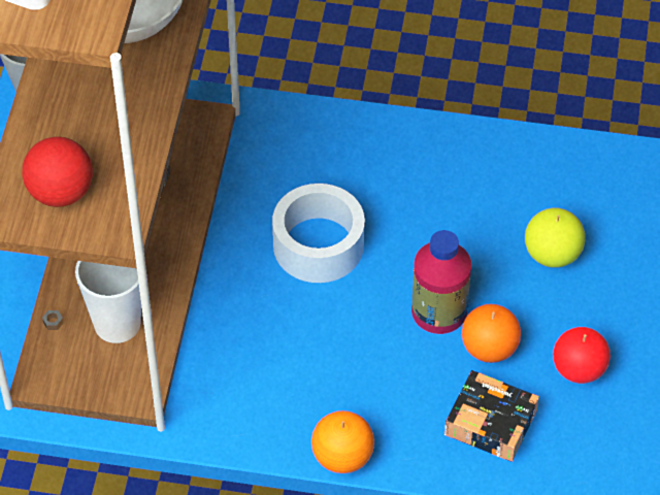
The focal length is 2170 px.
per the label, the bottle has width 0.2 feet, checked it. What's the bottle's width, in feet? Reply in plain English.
0.2 feet, going by the figure you gave.
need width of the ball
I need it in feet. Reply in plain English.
0.2 feet wide.
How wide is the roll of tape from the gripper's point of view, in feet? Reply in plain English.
0.3 feet
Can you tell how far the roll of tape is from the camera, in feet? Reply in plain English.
8.2 feet.
